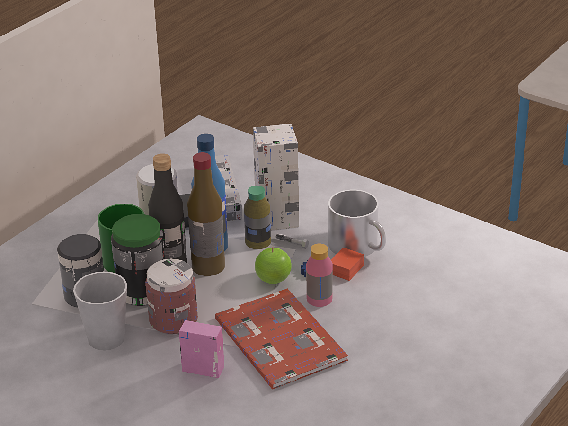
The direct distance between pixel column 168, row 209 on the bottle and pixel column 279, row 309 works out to 0.26 m.
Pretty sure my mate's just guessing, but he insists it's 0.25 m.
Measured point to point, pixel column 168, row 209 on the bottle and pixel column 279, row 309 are 0.26 m apart.
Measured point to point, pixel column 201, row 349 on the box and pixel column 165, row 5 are 3.4 m apart.
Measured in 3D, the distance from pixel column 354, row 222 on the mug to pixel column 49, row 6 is 3.28 m.
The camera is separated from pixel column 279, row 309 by 2.26 m.
